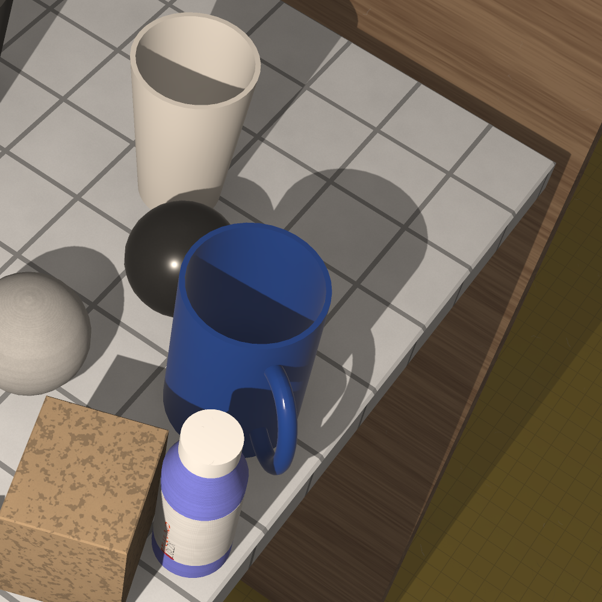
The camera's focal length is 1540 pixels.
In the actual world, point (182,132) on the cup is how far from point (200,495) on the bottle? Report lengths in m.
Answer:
Around 0.222 m.
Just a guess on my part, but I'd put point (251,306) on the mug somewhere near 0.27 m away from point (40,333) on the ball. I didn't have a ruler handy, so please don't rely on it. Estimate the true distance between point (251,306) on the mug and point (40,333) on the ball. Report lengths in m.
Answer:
Around 0.121 m.
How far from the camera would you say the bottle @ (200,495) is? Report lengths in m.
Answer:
Around 0.734 m.
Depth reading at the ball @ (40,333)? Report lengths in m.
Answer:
Around 0.802 m.
